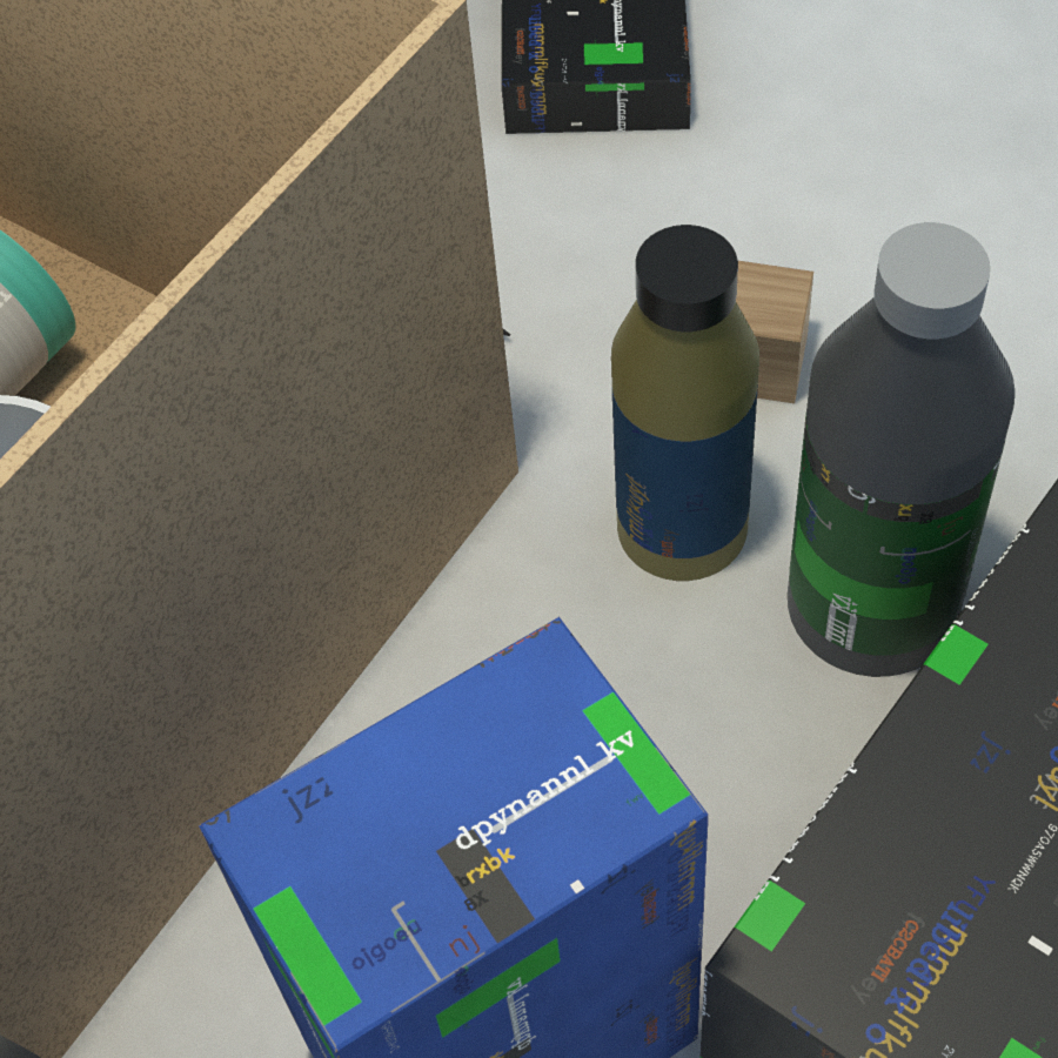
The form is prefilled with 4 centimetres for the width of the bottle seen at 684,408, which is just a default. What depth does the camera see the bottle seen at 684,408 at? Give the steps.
Actual span ≈ 4.5 cm
Edges: (613, 402), (756, 402)
Apparent span = 756 − 613 = 143 px
Focal length ≈ 1940 px
Depth = focal length × actual span / apparent span = 1940 × 4.5 / 143 = 61.0 cm
